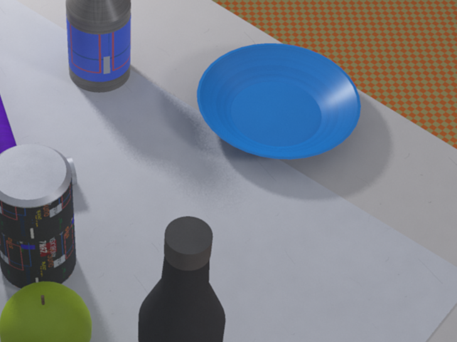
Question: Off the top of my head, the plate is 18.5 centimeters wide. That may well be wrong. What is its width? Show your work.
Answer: Depth ≈ 102.6 cm
Edge pixels: (197, 101), (360, 101)
Span in pixels = 360 - 197 = 163 px
Focal length ≈ 1060 px
Physical span = depth · span in pixels / focal length = 102.6 · 163 / 1060 = 15.8 cm
